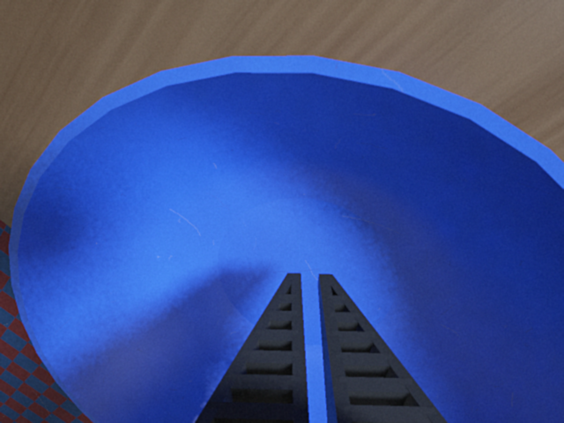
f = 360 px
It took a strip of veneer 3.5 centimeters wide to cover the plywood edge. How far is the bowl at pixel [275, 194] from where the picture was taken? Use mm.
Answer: 139 mm
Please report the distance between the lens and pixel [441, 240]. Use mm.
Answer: 127 mm
